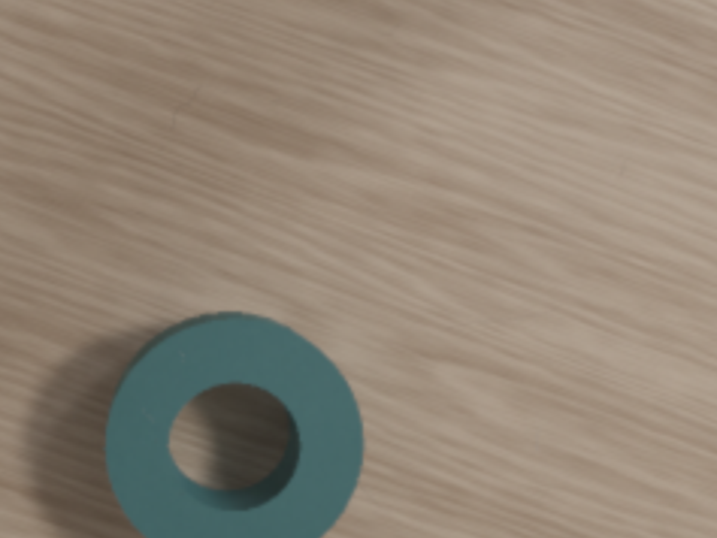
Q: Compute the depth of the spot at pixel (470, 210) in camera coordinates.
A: 274mm.
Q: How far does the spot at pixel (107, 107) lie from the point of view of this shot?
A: 253mm.
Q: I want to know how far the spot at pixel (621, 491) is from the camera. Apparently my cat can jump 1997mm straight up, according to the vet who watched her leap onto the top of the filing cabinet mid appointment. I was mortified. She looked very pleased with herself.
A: 287mm.
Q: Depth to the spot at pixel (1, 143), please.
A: 248mm.
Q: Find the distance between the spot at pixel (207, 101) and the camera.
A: 258mm.
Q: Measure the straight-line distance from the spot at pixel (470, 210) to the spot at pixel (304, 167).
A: 43mm.
